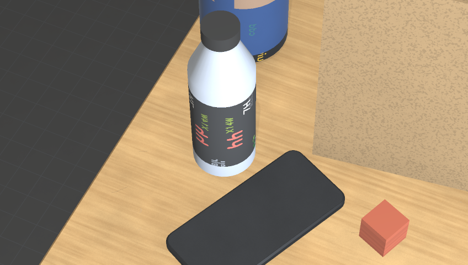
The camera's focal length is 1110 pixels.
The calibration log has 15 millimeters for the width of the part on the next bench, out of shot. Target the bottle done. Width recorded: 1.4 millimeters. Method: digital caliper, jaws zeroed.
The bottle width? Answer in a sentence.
I think there's been a mix-up: it looks like 53 millimeters, not 1.4 millimeters.
